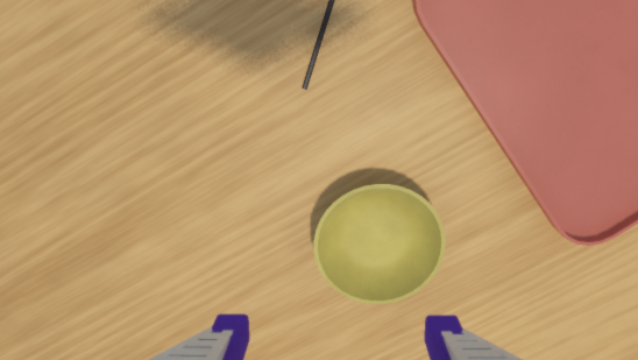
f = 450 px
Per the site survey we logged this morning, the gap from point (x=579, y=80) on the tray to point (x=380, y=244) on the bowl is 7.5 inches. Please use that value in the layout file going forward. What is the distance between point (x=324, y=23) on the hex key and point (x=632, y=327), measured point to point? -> 14.5 inches.
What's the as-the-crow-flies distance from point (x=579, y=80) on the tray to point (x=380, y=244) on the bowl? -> 7.5 inches.
